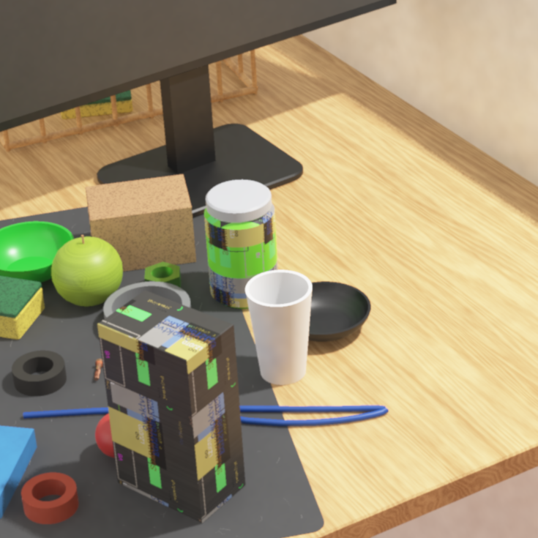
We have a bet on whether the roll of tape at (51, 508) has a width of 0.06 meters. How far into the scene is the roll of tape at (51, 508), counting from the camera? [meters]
1.48
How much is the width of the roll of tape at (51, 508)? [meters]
0.05
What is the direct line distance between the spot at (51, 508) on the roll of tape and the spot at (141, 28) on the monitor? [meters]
0.64
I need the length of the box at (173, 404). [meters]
0.2
